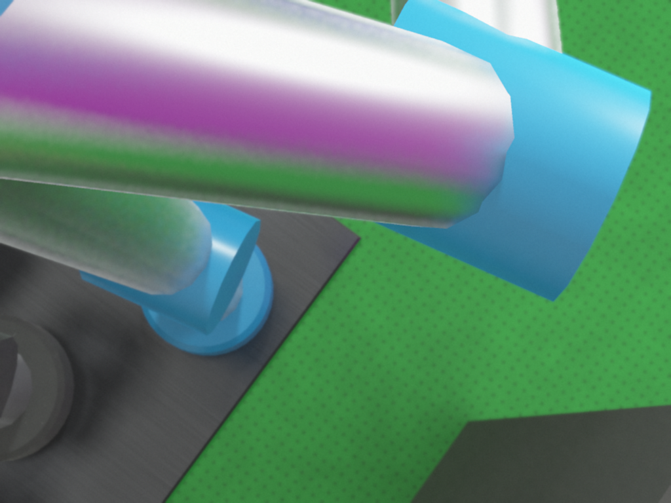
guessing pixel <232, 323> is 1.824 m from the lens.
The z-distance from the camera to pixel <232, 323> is 0.771 m.
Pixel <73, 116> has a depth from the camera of 0.218 m.
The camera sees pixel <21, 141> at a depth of 0.216 m.
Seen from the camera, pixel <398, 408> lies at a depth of 1.737 m.
